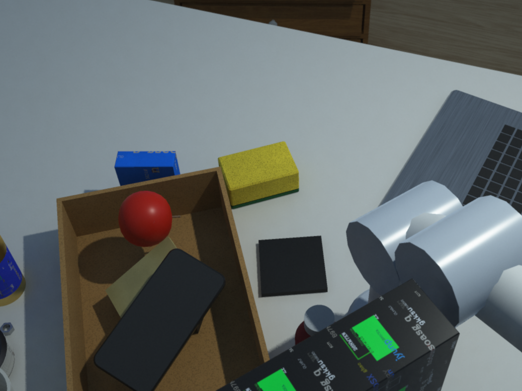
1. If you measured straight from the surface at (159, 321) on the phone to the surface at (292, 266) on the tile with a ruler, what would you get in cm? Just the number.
19
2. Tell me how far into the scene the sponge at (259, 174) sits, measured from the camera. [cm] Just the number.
93
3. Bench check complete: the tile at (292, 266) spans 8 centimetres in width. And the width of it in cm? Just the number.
8
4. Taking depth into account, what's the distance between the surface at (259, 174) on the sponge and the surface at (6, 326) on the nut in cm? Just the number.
36
